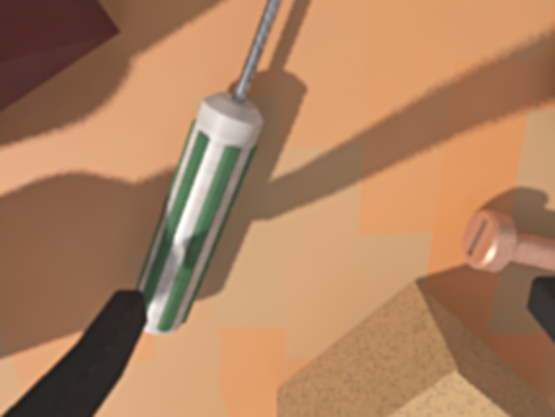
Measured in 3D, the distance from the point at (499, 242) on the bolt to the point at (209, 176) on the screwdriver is 8.6 cm.
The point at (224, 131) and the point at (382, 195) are 5.7 cm apart.
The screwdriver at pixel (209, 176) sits 11.8 cm from the camera.
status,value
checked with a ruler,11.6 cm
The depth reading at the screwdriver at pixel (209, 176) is 11.6 cm.
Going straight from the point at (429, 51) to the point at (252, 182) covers 6.3 cm.
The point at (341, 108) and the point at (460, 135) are 3.7 cm apart.
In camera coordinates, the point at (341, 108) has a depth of 12.5 cm.
